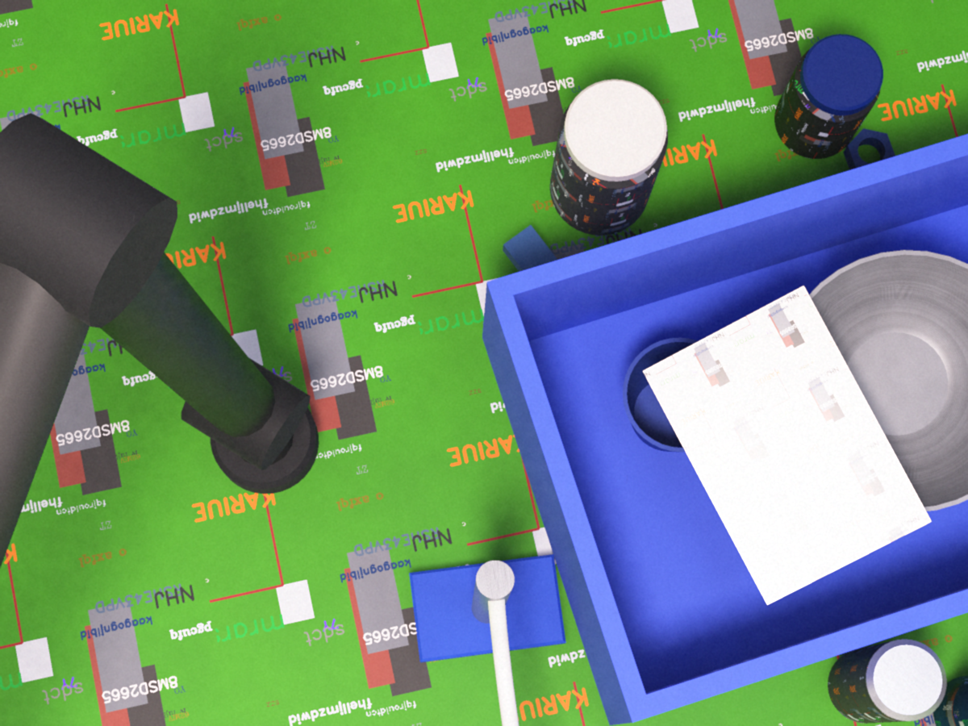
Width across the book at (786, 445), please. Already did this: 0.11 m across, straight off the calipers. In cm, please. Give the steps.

Real size = 11.0 cm (from the question)
No estimate is needed, so the answer is 11.0 cm.
